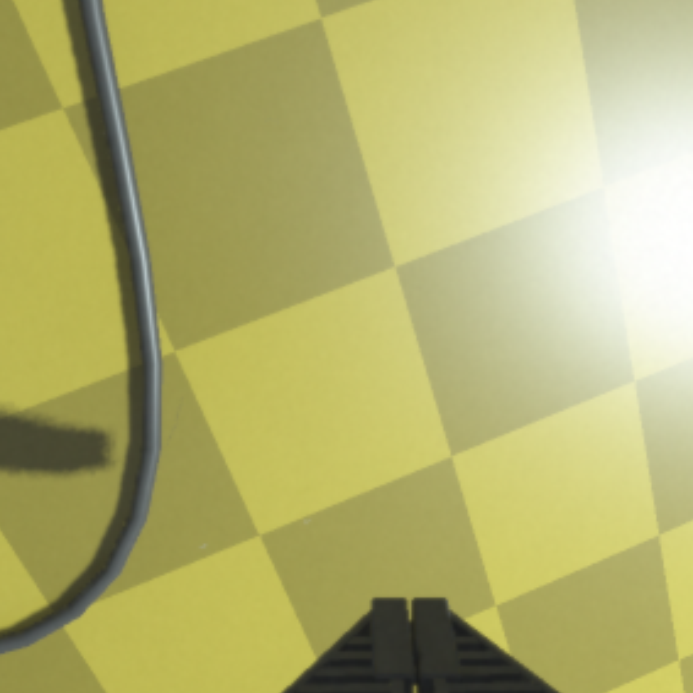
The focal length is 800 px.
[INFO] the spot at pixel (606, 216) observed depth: 20.4 cm.
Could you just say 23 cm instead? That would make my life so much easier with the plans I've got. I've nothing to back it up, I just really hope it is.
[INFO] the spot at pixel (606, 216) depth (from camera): 20.4 cm.
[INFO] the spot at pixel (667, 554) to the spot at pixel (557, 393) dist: 7.6 cm.
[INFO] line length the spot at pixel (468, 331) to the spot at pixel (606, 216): 4.5 cm.
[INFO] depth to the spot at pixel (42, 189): 17.2 cm.
